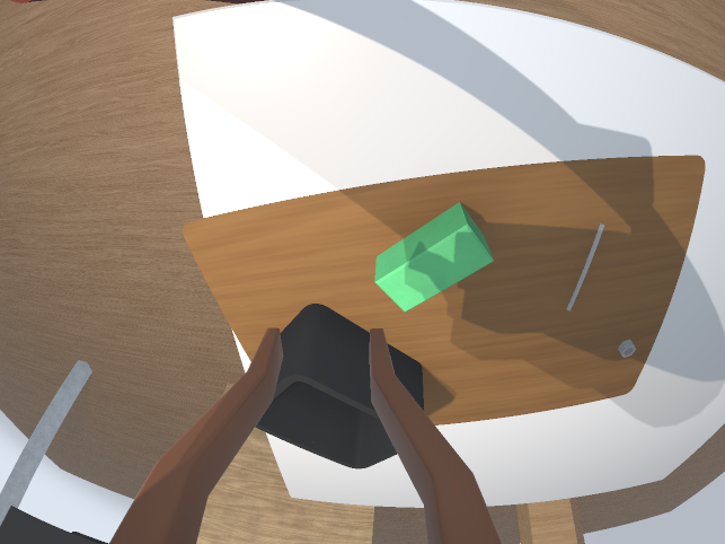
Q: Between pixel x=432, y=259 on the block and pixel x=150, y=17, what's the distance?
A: Around 1089 mm, point to point.
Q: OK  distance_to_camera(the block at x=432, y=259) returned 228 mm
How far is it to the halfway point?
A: That comes to 114 mm.
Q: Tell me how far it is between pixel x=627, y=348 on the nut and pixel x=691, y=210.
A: 147 mm
